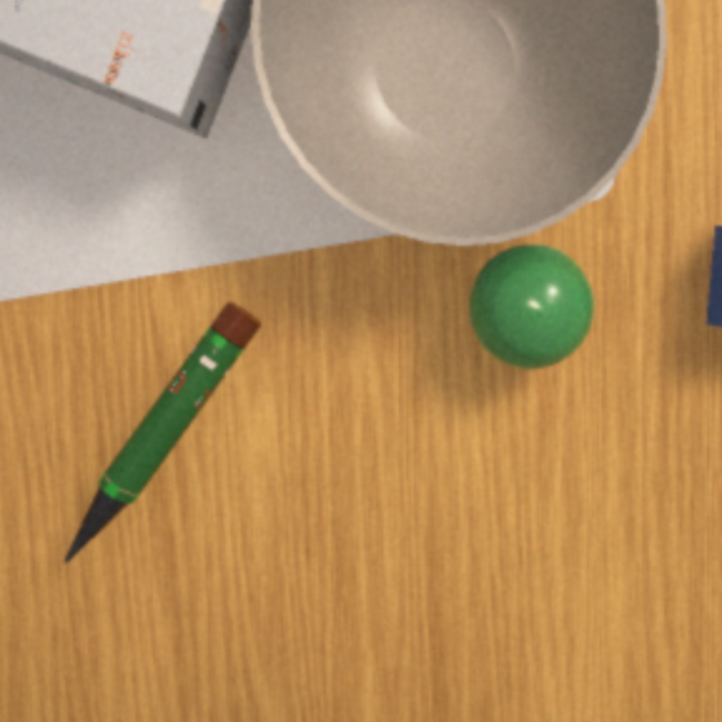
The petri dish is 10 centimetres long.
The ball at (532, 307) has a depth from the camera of 36.4 centimetres.
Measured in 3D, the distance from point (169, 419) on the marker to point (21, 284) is 9.1 centimetres.
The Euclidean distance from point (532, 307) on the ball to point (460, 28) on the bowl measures 13.7 centimetres.
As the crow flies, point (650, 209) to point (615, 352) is 7.2 centimetres.
